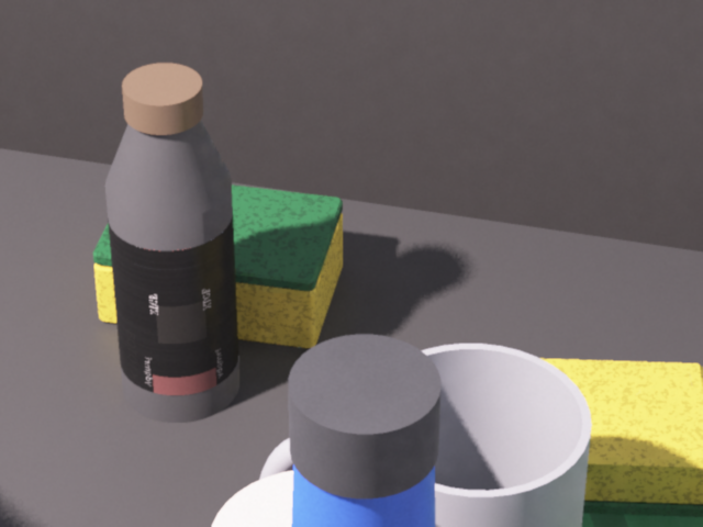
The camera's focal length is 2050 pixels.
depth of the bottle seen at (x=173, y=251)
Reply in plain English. The range from the camera to the bottle seen at (x=173, y=251) is 0.788 m.
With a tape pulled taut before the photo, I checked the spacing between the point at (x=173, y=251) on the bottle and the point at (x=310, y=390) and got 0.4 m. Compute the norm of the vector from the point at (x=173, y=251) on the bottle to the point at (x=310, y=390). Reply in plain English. The straight-line distance between the point at (x=173, y=251) on the bottle and the point at (x=310, y=390) is 0.4 m.
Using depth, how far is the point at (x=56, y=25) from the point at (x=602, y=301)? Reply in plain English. A straight line from the point at (x=56, y=25) to the point at (x=602, y=301) would be 0.488 m long.
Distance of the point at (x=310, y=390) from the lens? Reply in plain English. The distance between the lens and the point at (x=310, y=390) is 0.405 m.
